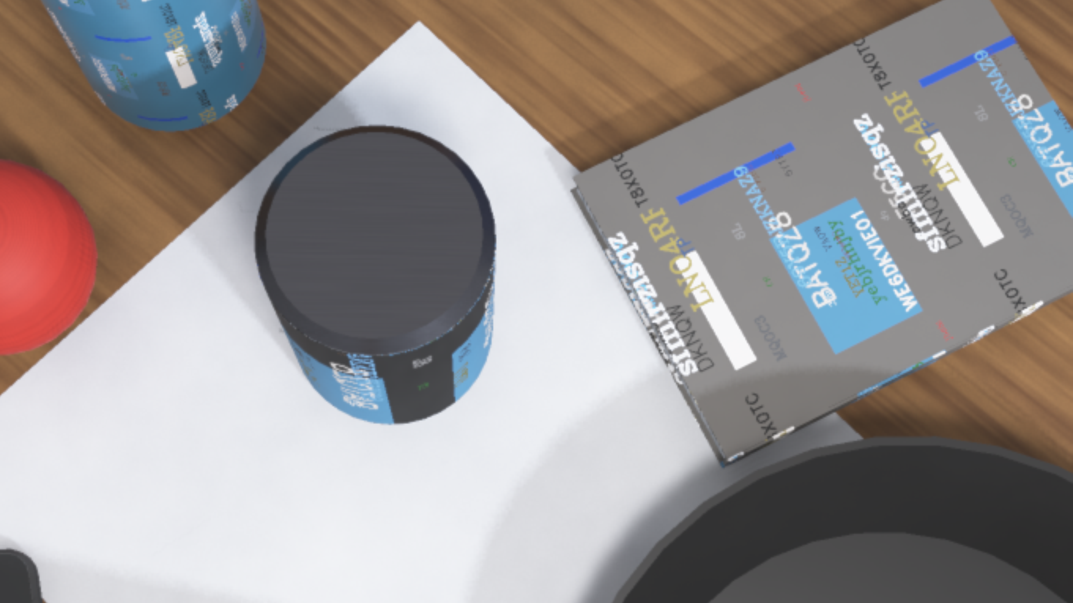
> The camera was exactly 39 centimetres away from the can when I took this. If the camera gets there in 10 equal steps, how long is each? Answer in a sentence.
That comes to 3.9 centimetres.
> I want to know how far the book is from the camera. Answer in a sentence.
It's 47.7 centimetres away.
